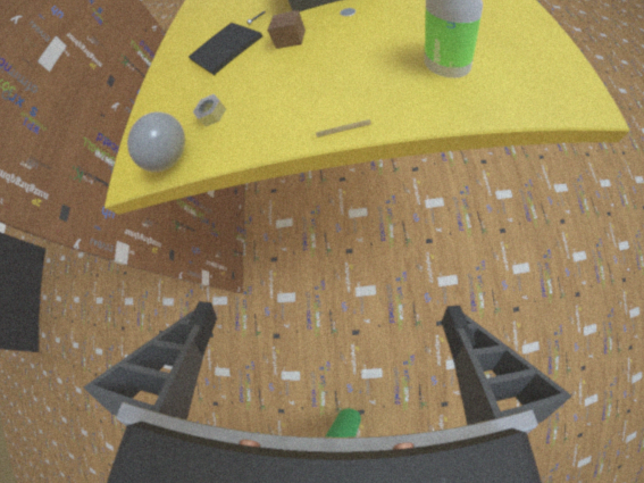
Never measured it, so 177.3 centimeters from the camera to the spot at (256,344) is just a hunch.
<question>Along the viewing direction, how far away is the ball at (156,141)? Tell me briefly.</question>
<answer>24.1 centimeters.</answer>
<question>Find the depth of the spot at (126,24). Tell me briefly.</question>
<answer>The depth is 53 centimeters.</answer>
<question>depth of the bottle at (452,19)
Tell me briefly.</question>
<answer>Around 17.7 centimeters.</answer>
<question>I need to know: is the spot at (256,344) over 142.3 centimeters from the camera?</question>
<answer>No</answer>
